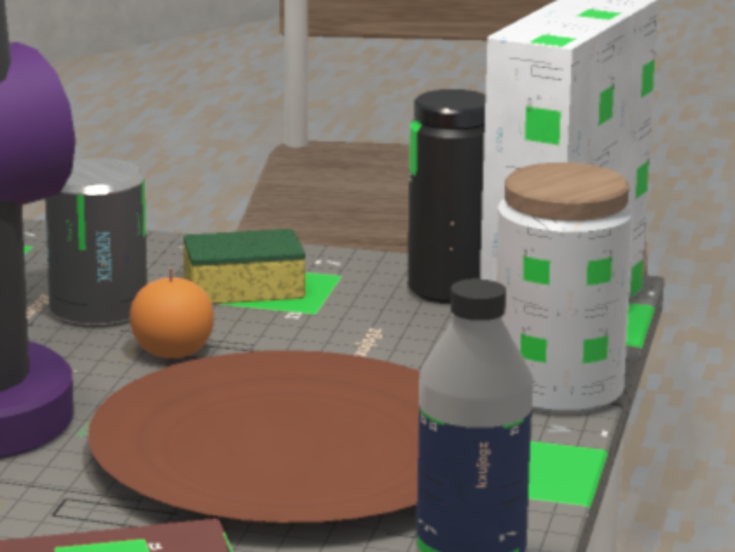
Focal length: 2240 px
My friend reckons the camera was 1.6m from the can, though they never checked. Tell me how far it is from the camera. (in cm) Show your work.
Actual size ≈ 7.2 cm
Endpoints: (48, 243), (145, 243)
Size in pixels = 145 - 48 = 97 px
Depth = focal length * actual size / size in pixels = 2240 * 7.2 / 97 = 166.3 cm
